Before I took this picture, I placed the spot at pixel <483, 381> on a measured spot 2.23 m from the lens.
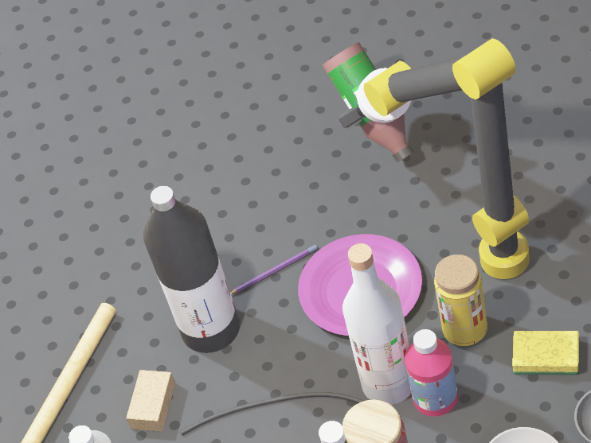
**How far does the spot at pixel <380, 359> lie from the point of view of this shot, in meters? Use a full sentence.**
The range from the camera to the spot at pixel <380, 359> is 2.14 m.

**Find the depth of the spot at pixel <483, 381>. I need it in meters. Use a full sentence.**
Seen from the camera, the spot at pixel <483, 381> lies at a depth of 2.23 m.

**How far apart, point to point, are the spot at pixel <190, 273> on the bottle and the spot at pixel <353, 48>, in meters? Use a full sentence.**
The vector from the spot at pixel <190, 273> on the bottle to the spot at pixel <353, 48> has a length of 0.46 m.

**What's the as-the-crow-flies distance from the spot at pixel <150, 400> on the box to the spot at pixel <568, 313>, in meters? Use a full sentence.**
From the spot at pixel <150, 400> on the box to the spot at pixel <568, 313> it is 0.6 m.

